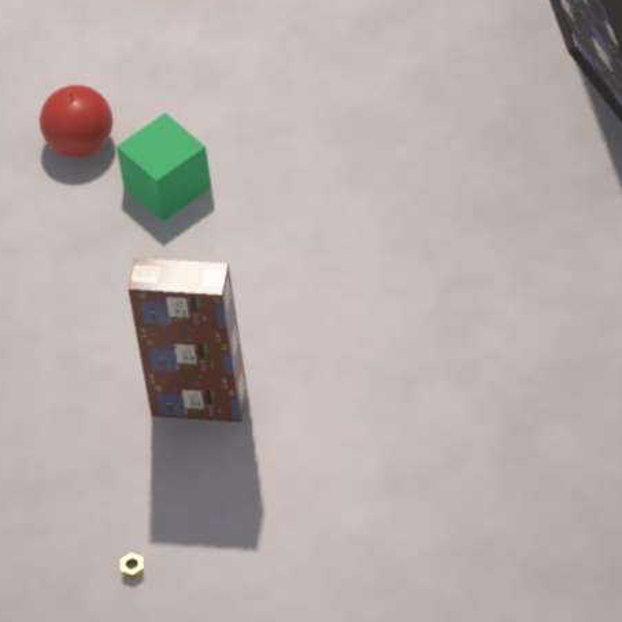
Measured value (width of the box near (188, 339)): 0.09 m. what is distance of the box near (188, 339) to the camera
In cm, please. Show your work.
Actual size: about 9.0 cm (your figure)
Endpoints: (139, 347), (238, 332)
Size in the image = sqrt((238 - 139)^2 + (347 - 332)^2) = 100 px
Focal length: about 3950 px
Distance = focal length * actual size / size in the image = 3950 * 9.0 / 100 = 355.5 cm
